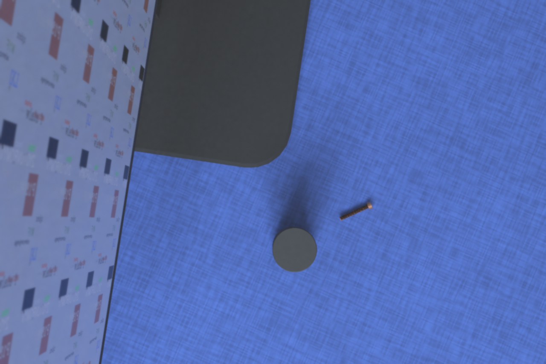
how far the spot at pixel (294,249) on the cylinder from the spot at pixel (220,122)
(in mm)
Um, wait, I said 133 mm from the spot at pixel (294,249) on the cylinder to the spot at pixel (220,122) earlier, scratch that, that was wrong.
~102 mm
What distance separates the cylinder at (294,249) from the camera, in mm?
~500 mm
